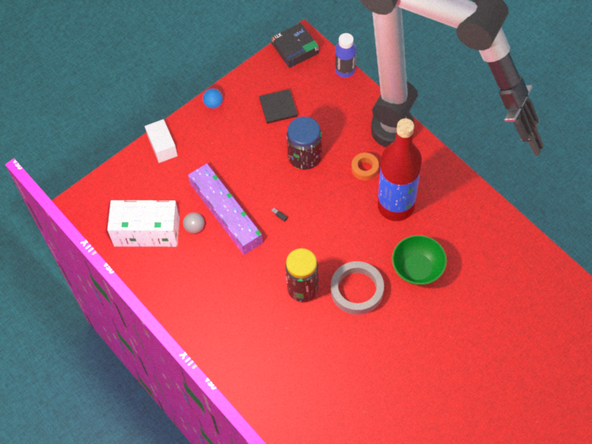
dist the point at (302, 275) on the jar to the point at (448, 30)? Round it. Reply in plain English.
Somewhere around 140 cm.
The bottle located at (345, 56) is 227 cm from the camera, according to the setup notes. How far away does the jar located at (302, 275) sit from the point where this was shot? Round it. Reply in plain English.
Depth: 199 cm.
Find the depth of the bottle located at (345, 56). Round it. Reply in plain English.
According to the information above, 227 cm.
